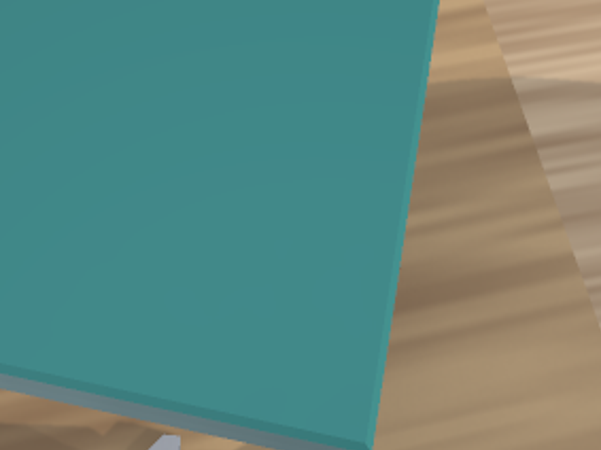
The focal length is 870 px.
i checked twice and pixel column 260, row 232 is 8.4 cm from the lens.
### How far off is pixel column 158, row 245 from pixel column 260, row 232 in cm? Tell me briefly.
I get 1 cm.

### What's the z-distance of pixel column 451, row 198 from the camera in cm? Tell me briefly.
The depth is 12.7 cm.

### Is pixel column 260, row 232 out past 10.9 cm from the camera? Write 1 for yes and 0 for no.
0

